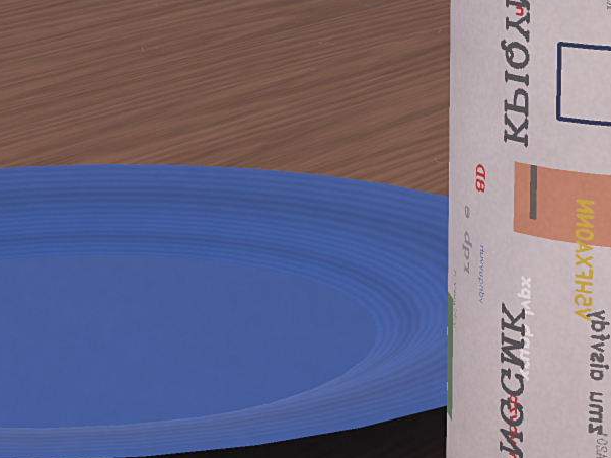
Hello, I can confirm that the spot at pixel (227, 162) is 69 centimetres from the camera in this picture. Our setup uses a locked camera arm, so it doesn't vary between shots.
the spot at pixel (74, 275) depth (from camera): 55 centimetres.
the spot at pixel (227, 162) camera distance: 69 centimetres.
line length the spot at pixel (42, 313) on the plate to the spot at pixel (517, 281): 19 centimetres.
